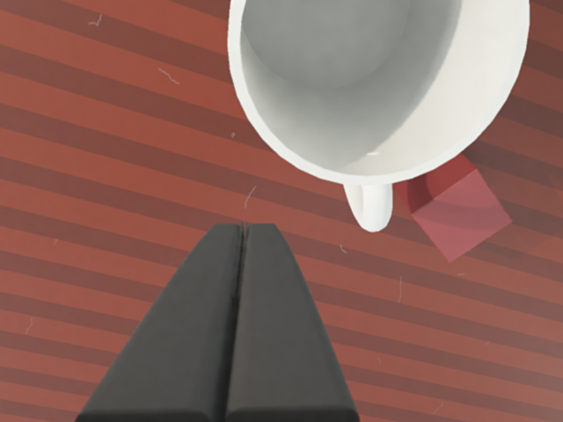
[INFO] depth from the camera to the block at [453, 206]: 9.6 inches
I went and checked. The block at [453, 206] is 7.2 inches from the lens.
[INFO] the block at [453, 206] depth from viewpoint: 7.2 inches
